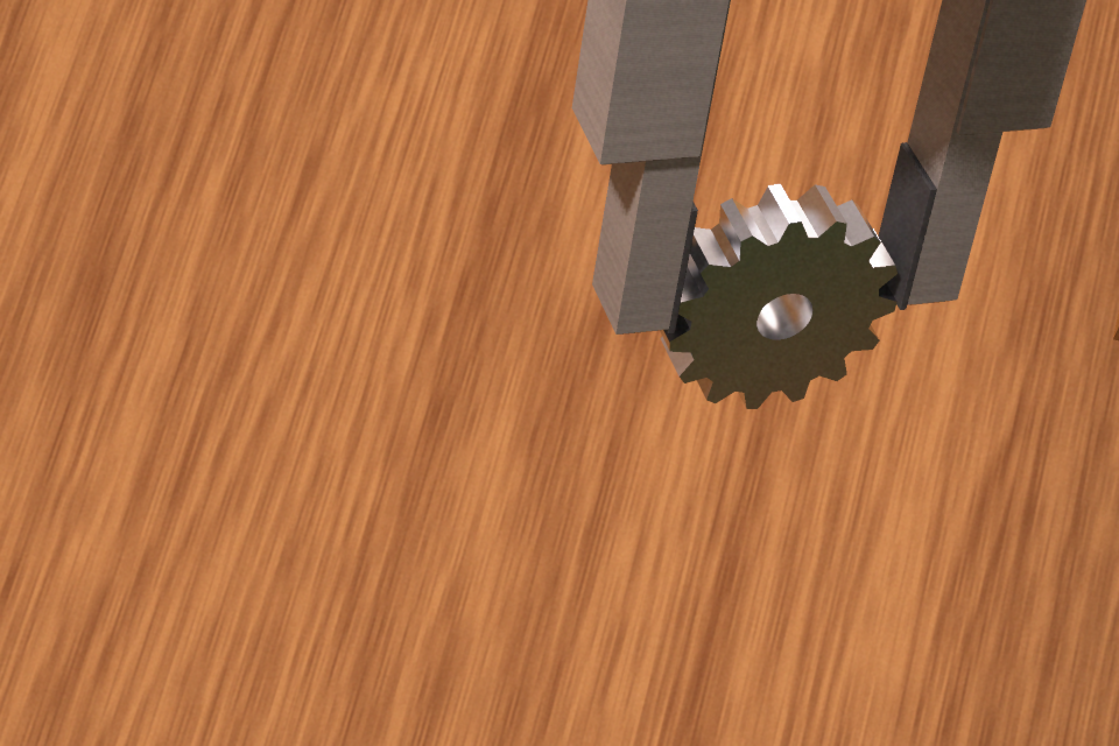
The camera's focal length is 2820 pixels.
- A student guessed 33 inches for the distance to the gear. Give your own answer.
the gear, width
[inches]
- 2.2 inches
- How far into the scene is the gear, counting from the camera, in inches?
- 25.6 inches
